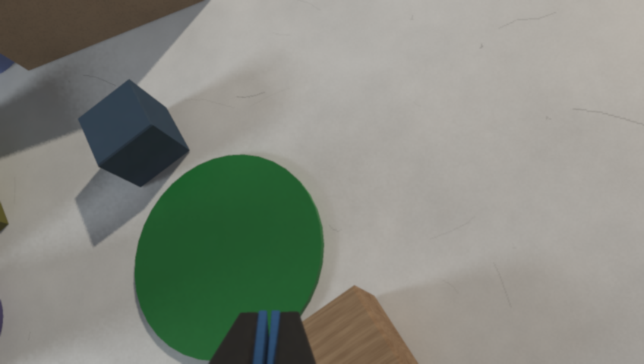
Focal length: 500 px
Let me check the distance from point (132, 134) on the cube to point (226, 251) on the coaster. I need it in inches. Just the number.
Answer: 2.9
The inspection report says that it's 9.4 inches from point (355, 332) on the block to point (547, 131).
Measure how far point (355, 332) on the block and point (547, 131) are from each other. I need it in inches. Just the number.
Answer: 9.4
